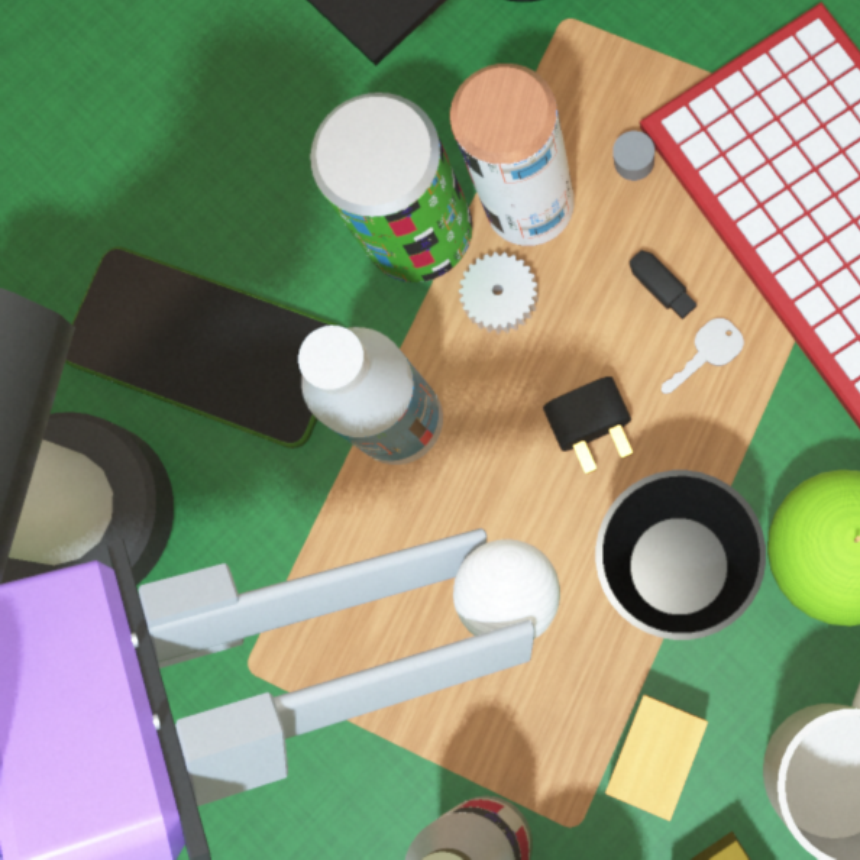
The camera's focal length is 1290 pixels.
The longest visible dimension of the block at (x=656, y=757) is 54 millimeters.
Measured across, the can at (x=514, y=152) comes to 51 millimeters.
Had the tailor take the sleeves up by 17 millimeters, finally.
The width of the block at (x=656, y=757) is 35 millimeters.
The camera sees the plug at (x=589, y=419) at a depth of 717 millimeters.
